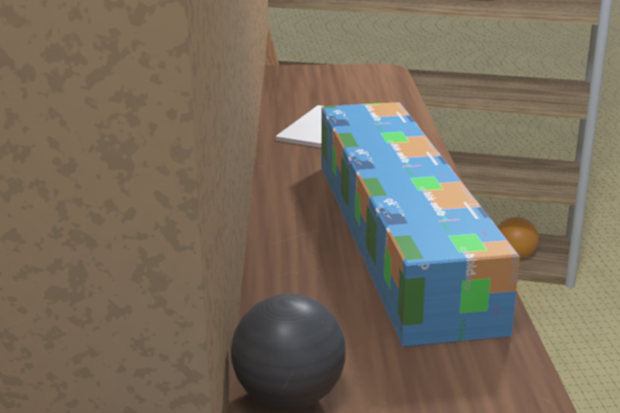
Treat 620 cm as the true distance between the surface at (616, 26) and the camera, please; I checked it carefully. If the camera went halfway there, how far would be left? 310 cm
